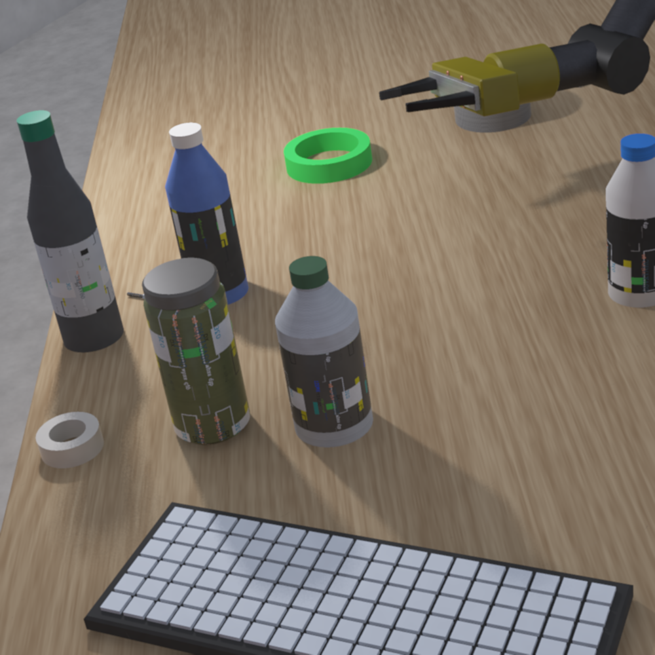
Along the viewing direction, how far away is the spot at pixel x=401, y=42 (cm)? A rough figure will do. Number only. 184
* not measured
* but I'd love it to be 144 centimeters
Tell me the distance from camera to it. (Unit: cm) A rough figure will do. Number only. 184
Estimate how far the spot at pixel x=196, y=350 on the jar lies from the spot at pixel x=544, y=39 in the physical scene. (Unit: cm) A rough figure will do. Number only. 95
